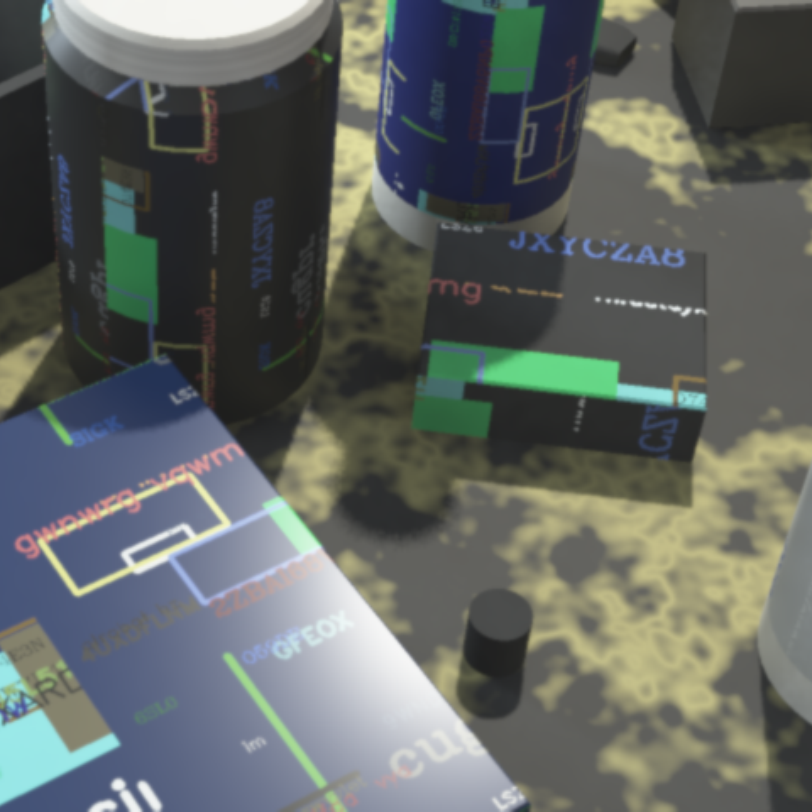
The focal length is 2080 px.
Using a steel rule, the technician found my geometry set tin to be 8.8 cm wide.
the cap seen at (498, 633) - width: 1.7 cm
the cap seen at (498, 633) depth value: 55 cm
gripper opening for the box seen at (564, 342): 8.3 cm
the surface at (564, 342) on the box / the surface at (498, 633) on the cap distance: 10.5 cm
